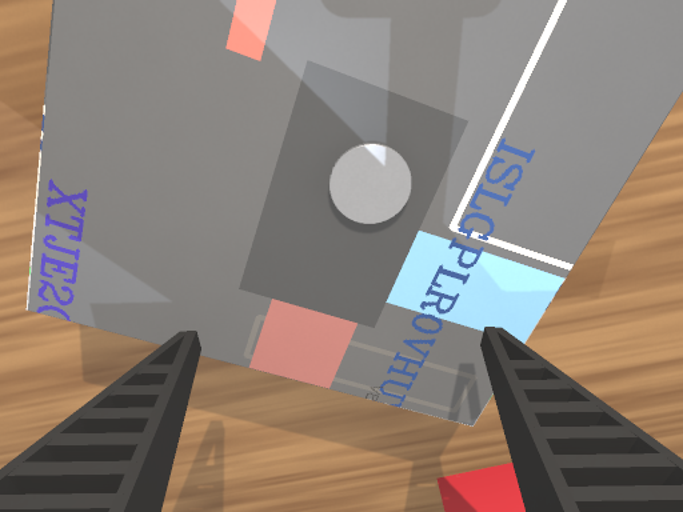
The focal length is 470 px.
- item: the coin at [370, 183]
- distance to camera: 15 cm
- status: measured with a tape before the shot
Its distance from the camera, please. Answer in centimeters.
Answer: 15 cm
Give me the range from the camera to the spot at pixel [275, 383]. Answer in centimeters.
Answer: around 23 cm
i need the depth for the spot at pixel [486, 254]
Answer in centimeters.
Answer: around 16 cm
